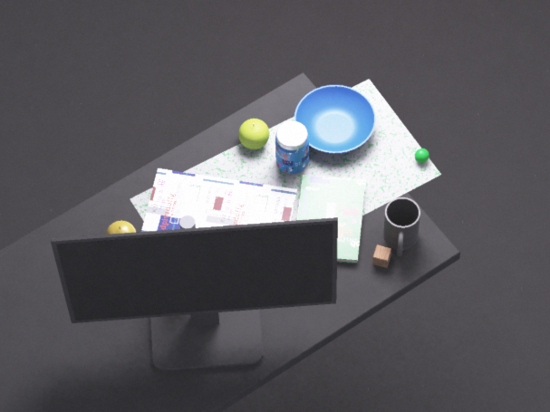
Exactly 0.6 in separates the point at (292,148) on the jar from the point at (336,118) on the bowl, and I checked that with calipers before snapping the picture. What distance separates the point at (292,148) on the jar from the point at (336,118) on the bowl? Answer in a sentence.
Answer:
It looks closer to 0.6 feet, so I'd double-check that 0.6 in.
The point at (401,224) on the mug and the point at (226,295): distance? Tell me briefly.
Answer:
That's roughly 1.5 feet.
